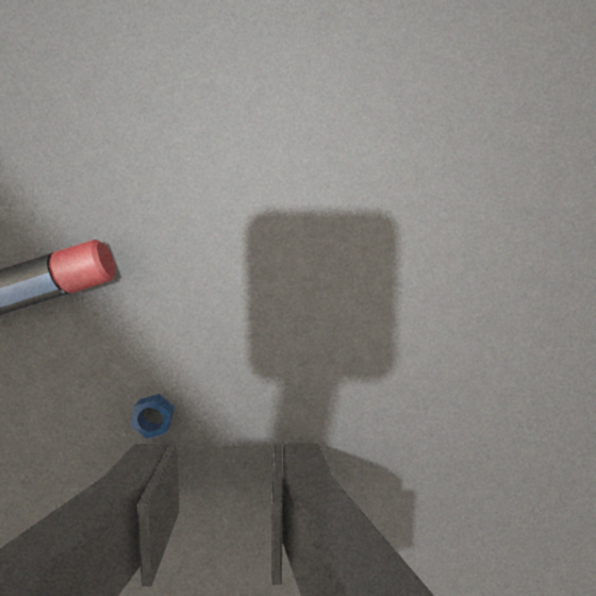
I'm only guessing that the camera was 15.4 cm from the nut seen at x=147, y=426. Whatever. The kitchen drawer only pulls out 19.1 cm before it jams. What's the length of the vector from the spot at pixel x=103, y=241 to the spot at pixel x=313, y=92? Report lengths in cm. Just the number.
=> 6.5
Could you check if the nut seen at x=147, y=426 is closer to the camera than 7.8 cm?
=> No.
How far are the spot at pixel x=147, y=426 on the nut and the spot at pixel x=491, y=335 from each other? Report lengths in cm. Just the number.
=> 9.7
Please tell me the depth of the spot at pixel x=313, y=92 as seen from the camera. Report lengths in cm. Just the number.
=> 11.5
